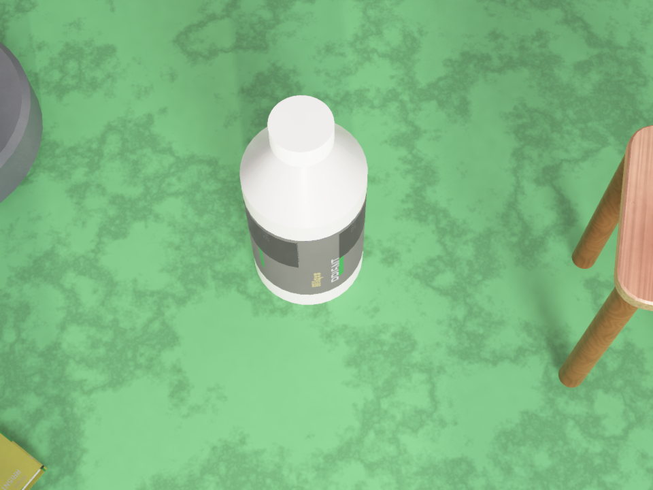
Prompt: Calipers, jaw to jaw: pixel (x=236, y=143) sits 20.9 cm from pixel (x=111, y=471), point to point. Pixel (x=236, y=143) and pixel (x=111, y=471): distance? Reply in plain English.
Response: 20.9 cm

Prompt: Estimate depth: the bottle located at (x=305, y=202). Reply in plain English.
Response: It's 46.8 cm away.

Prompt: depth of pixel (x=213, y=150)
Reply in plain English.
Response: The camera is 60.9 cm from pixel (x=213, y=150).

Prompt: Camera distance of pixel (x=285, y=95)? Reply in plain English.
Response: The camera is 62.5 cm from pixel (x=285, y=95).

